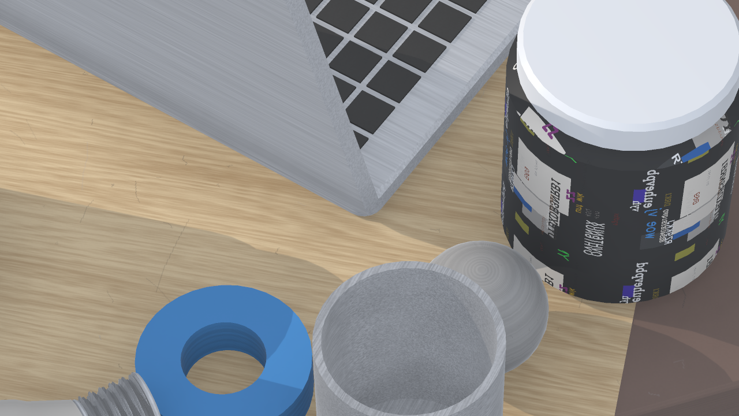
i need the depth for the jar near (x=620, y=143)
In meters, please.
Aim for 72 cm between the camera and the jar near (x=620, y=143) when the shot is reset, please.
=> 0.906 m
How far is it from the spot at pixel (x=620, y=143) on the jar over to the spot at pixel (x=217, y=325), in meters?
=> 0.17 m
